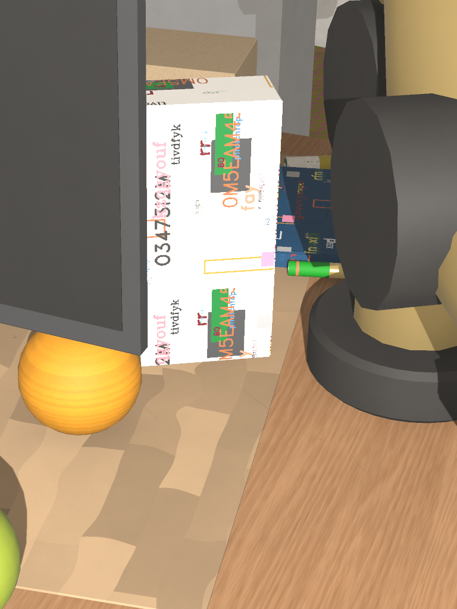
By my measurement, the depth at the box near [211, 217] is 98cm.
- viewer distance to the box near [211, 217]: 98cm.
